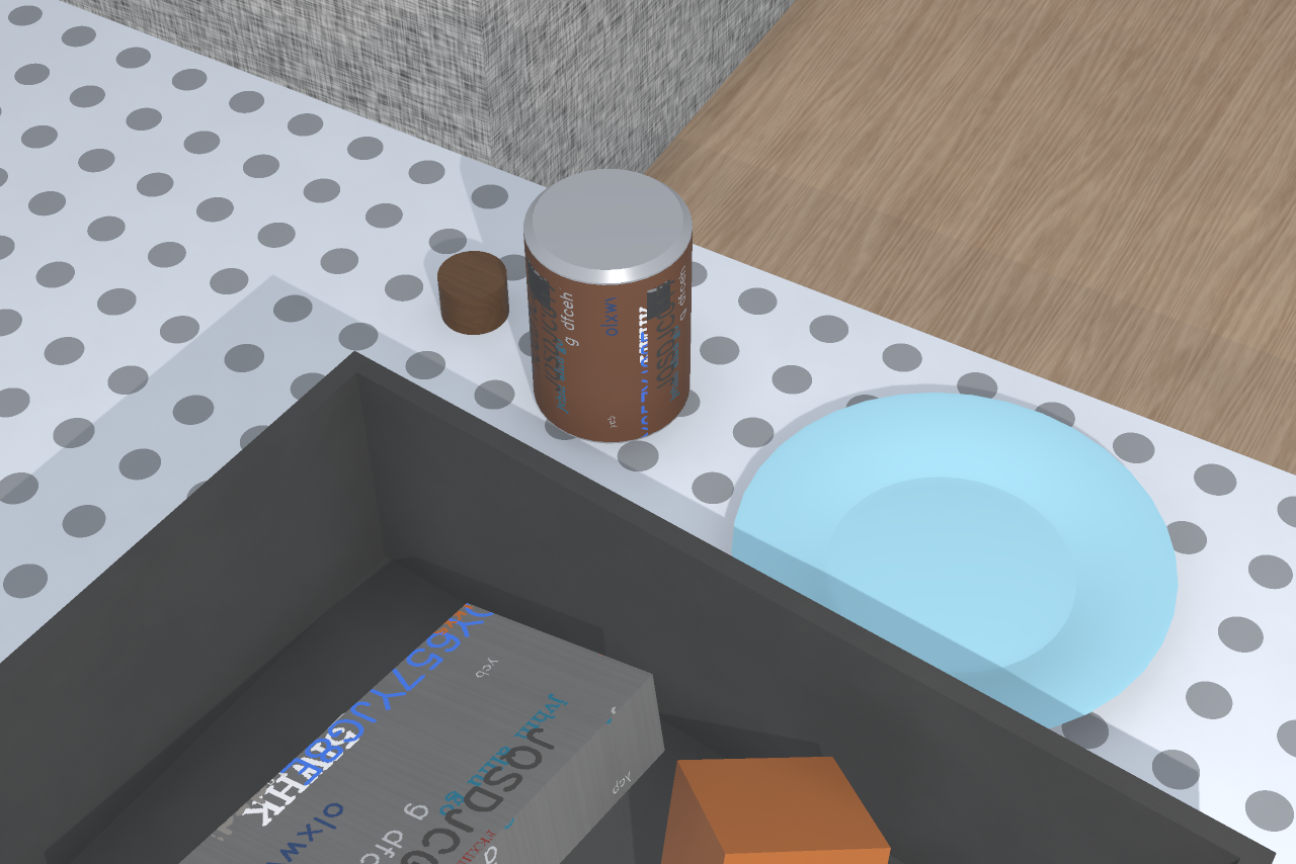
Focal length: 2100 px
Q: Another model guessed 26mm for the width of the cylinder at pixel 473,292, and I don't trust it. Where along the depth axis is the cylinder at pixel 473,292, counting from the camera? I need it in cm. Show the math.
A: Real size ≈ 3.3 cm
Endpoints: (439, 295), (507, 290)
Size in the image = √((507 − 439)² + (295 − 290)²) = 68 px
Distance from the camera = focal length × real size / size in the image = 2100 × 3.3 / 68 = 101.9 cm
